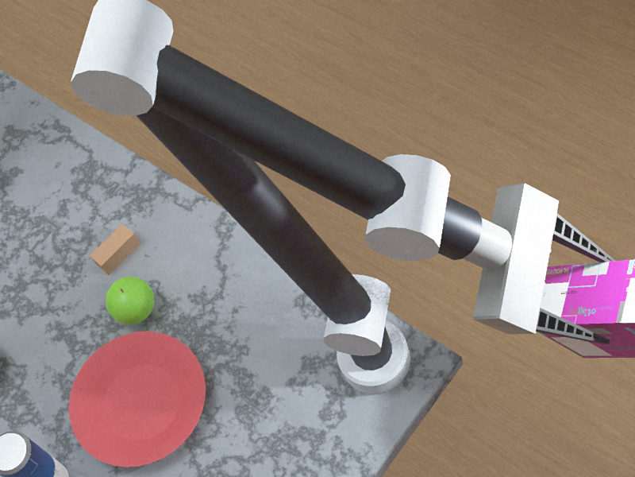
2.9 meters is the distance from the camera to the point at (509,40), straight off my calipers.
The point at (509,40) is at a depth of 2.9 meters.
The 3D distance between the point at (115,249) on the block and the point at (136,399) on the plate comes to 0.22 meters.
